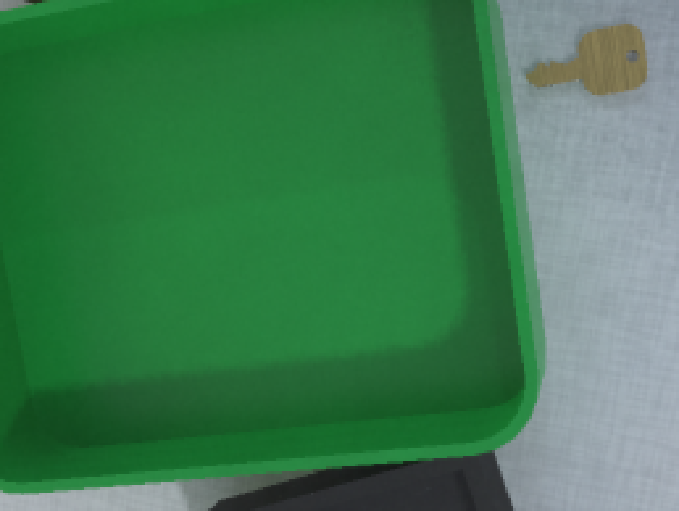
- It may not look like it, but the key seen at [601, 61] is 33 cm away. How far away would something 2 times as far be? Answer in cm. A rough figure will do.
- 66 cm
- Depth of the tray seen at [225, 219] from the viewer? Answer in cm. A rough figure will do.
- 37 cm
